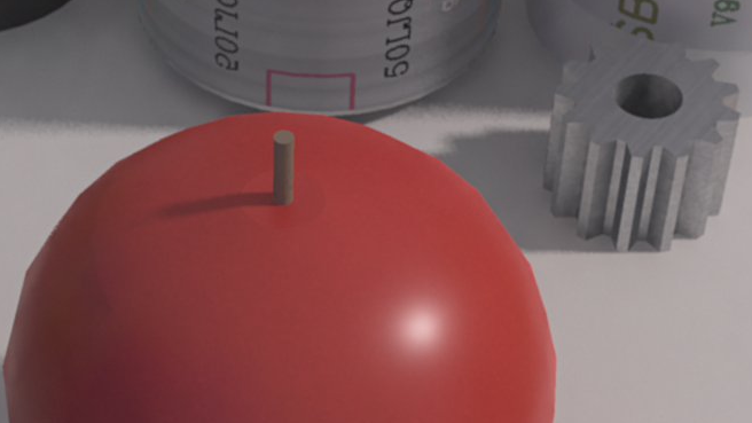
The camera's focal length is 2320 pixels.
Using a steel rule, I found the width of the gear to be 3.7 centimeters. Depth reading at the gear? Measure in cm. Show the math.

Physical size = 3.7 cm (as stated)
Edge pixels: (550, 133), (730, 158)
Apparent size = sqrt((730 - 550)^2 + (158 - 133)^2) = 182 px
Distance from the camera = focal length * physical size / apparent size = 2320 * 3.7 / 182 = 47.2 cm
